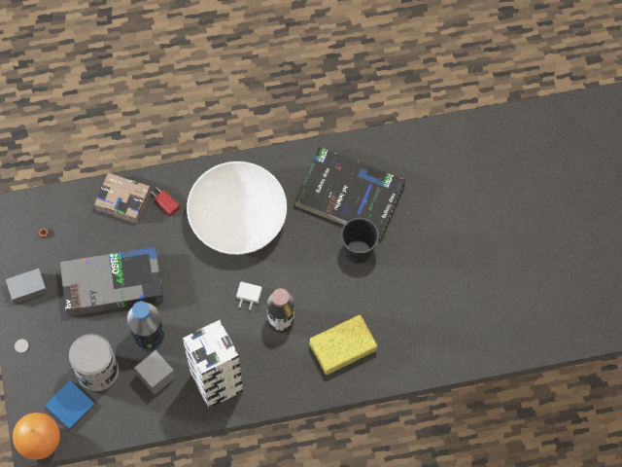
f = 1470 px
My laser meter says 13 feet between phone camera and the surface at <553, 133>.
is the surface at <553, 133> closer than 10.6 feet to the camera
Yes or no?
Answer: No.
